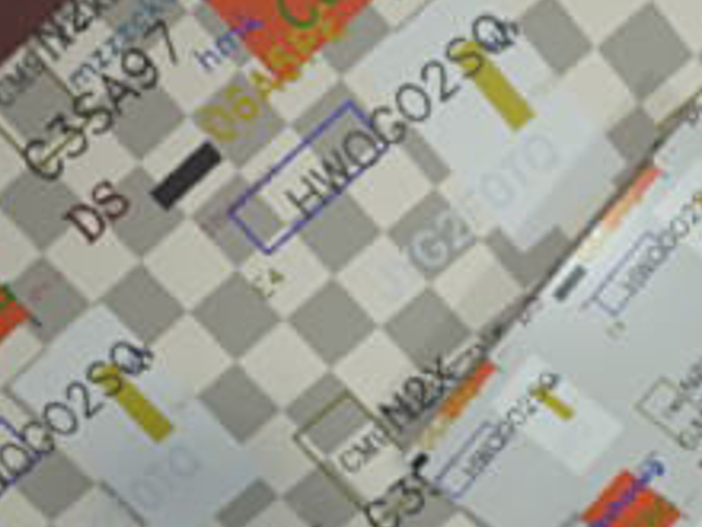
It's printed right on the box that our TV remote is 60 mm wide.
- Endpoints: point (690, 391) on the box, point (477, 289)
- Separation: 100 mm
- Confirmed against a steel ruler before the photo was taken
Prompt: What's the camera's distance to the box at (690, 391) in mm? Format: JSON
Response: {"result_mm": 334}

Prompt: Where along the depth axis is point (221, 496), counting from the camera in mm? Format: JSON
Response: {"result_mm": 405}

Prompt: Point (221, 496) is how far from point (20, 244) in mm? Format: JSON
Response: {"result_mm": 137}

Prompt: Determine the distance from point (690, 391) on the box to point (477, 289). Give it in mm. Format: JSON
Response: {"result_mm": 100}

